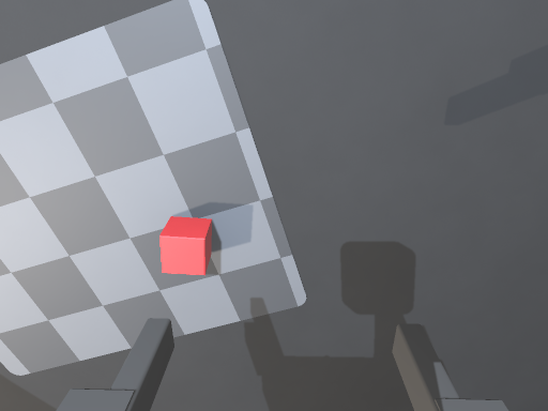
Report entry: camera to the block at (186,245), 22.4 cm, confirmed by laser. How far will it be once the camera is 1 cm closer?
21.4 cm
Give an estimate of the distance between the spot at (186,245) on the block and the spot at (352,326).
16.9 cm
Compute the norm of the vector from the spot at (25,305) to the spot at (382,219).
30.2 cm
